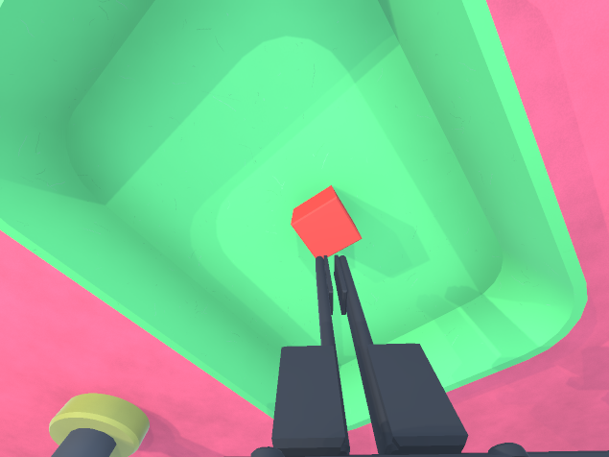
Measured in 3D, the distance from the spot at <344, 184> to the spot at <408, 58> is 70 millimeters.
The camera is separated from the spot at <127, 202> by 145 millimeters.
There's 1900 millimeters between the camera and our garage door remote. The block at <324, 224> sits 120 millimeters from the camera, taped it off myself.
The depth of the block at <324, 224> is 120 millimeters.
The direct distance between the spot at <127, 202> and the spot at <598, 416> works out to 504 millimeters.
